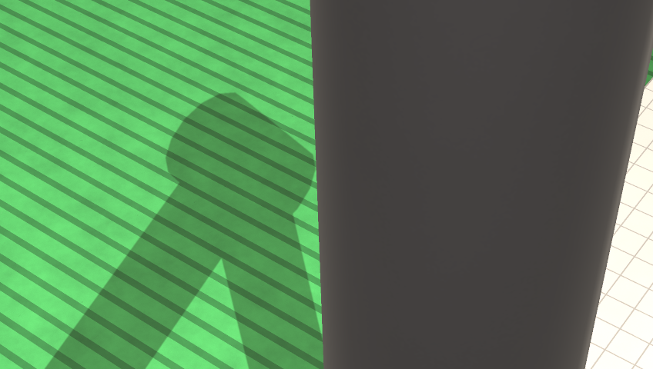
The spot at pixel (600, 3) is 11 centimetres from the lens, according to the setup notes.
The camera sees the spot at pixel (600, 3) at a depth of 11 centimetres.
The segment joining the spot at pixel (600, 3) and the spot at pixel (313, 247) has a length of 131.4 centimetres.
